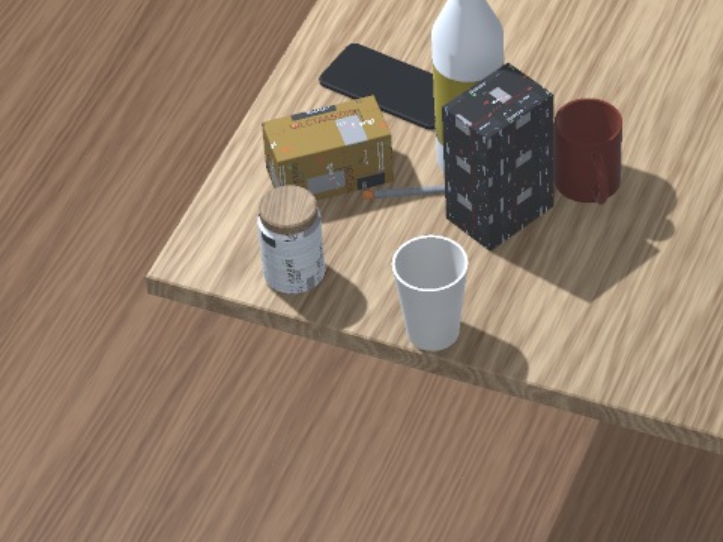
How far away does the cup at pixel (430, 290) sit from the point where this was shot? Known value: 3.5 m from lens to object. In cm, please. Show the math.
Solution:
Depth = 350.0 cm (from the question)
There's nothing to calculate: the depth is 350.0 cm.
